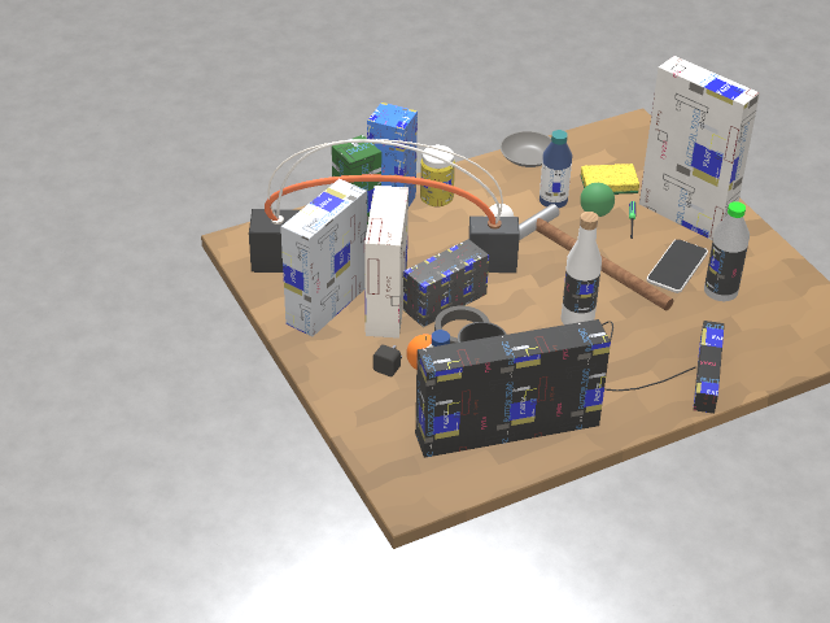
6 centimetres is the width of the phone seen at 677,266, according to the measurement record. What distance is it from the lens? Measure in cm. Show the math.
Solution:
True size = 6.0 cm (from the question)
Edge pixels: (663, 256), (692, 276)
Size in pixels = sqrt((692 - 663)^2 + (276 - 256)^2) = 35 px
Focal length ≈ 1540 px
Depth = focal length * true size / size in pixels = 1540 * 6.0 / 35 = 264.0 cm
